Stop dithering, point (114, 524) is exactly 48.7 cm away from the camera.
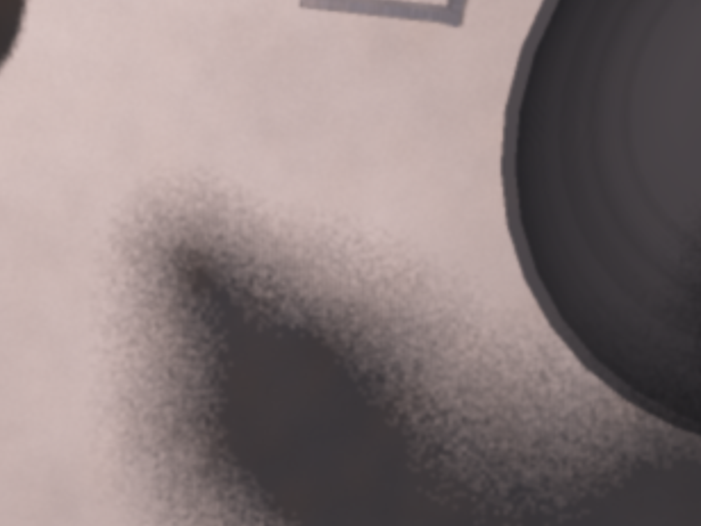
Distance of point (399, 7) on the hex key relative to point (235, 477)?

15.6 cm

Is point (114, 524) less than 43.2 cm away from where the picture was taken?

no

